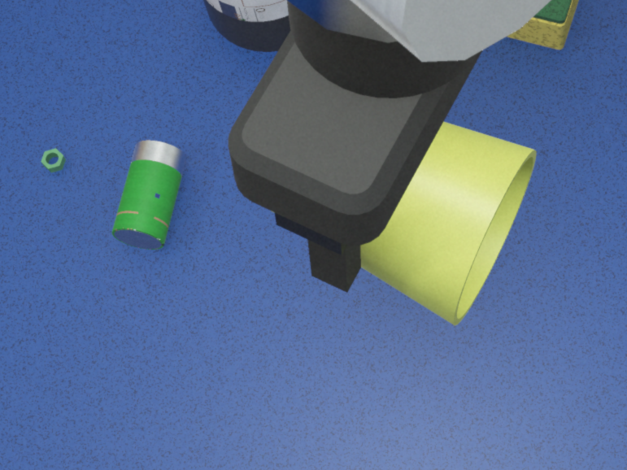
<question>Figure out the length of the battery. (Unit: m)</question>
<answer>0.067 metres.</answer>
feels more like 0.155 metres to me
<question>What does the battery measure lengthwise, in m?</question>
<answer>0.067 metres.</answer>
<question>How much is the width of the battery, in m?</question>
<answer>0.032 metres.</answer>
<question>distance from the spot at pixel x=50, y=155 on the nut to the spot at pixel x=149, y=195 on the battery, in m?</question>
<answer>0.09 metres.</answer>
